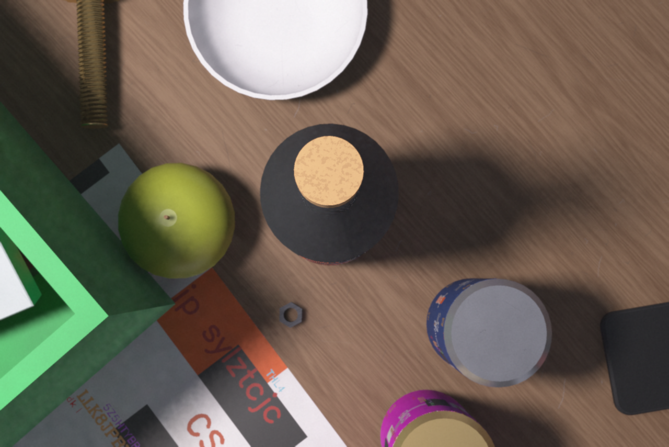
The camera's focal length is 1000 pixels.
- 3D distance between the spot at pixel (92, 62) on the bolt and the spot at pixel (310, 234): 10.8 inches
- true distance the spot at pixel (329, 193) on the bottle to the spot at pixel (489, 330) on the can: 8.5 inches
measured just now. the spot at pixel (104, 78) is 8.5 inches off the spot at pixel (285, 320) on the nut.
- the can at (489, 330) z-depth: 24.1 inches
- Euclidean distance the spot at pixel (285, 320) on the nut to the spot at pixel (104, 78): 8.5 inches
